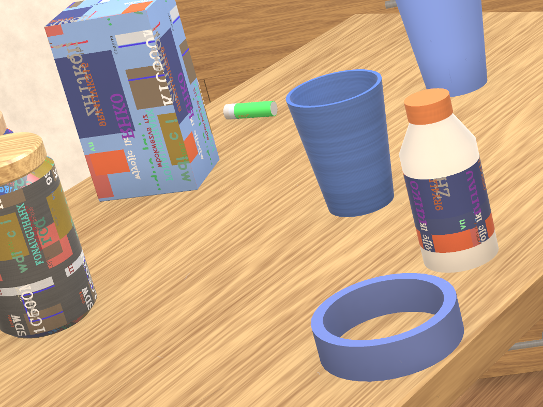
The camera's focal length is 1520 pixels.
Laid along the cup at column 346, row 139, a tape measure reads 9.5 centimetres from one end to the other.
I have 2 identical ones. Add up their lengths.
19 centimetres

